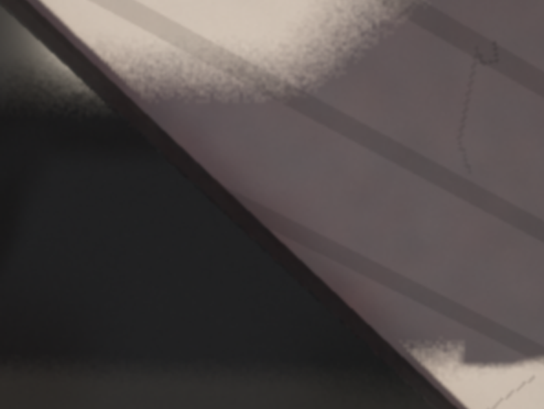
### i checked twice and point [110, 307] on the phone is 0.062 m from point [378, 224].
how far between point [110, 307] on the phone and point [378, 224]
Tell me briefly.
Straight-line distance, point [110, 307] on the phone to point [378, 224]: 0.062 m.

